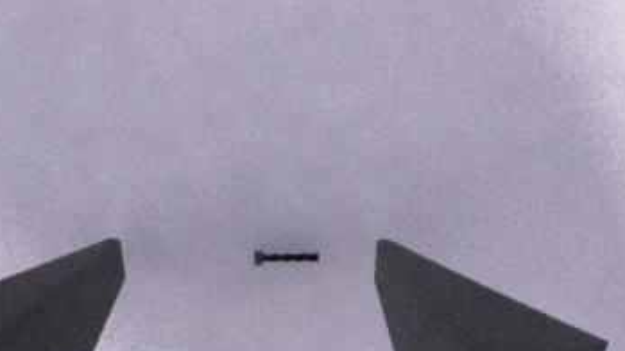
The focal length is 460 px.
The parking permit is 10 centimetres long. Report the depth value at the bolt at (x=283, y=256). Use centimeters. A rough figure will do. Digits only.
14
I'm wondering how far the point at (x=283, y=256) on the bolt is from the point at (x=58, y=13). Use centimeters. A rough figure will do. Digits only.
10
